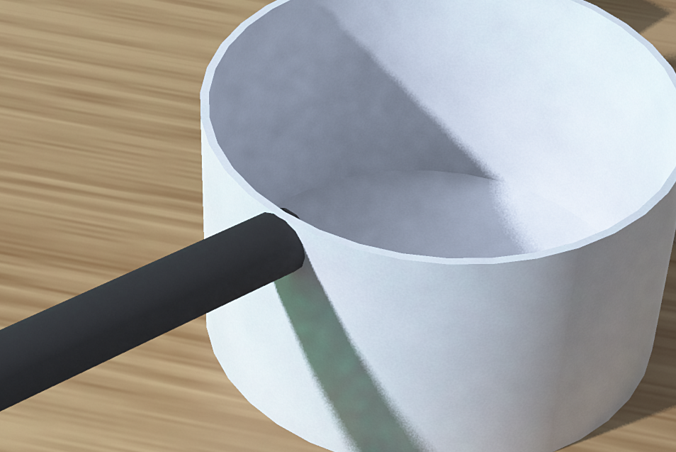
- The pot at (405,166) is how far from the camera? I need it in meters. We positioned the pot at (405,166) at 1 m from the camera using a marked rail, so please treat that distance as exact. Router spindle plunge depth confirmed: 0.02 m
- The pot at (405,166) is at a depth of 1 m.
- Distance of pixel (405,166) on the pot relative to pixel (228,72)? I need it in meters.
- A straight line from pixel (405,166) on the pot to pixel (228,72) would be 0.115 m long.
